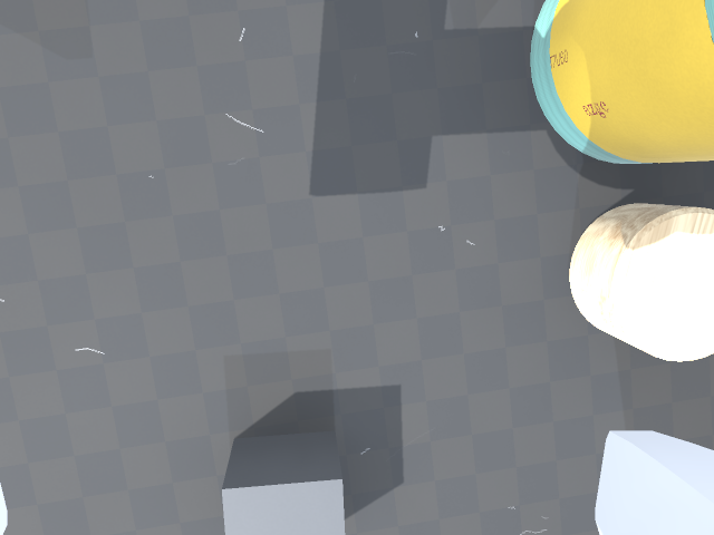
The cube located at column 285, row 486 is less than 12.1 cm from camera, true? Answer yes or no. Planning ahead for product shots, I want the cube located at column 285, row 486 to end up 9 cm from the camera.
no

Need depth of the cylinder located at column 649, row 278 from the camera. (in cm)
roughly 17.1 cm

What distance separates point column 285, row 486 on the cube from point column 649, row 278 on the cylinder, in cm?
roughly 11.7 cm

